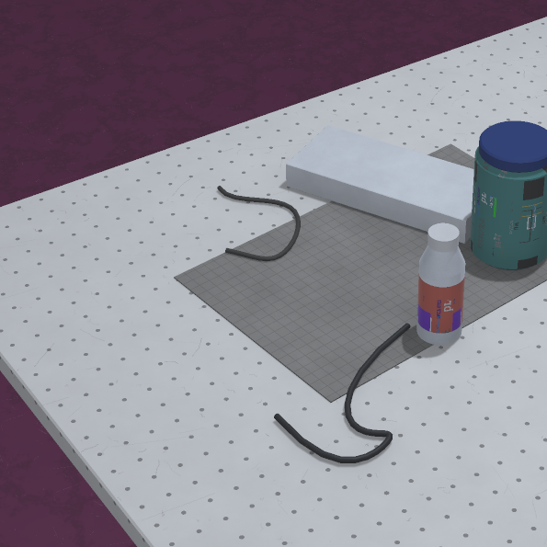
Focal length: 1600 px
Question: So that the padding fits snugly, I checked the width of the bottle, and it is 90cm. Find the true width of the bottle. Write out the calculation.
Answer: 90cm can't be right, so I'll go by the picture.
Distance ≈ 156.1 cm
Edge pixels: (418, 283), (463, 284)
Apparent size = √((463 − 418)² + (284 − 283)²) = 45 px
Real size = distance × apparent size ÷ focal length = 156.1 × 45 ÷ 1600 = 4.4 cm
